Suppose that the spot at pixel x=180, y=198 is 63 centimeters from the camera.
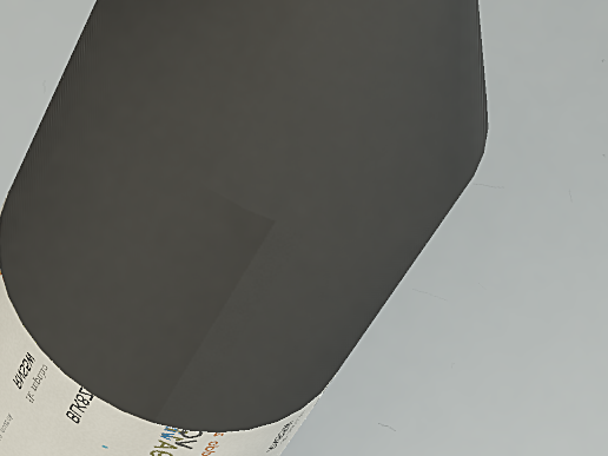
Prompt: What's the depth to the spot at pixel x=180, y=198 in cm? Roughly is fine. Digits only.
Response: 63

